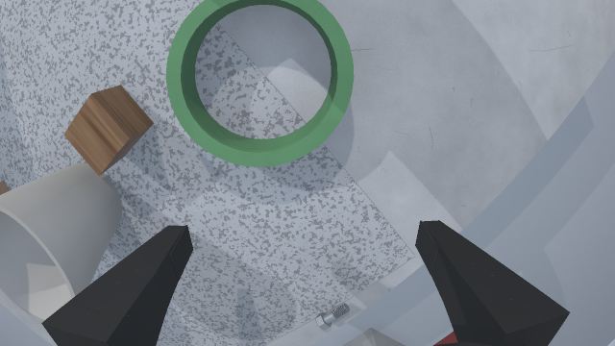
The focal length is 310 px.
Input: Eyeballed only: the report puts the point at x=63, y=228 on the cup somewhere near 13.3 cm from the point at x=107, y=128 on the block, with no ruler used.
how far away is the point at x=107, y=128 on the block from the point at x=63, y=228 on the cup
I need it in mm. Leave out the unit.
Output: 56
